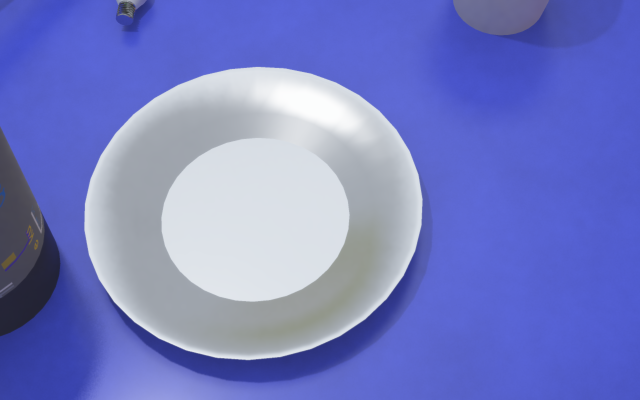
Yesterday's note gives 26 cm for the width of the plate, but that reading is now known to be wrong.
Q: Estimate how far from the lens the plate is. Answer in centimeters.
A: 65.2
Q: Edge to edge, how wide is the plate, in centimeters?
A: 19.8
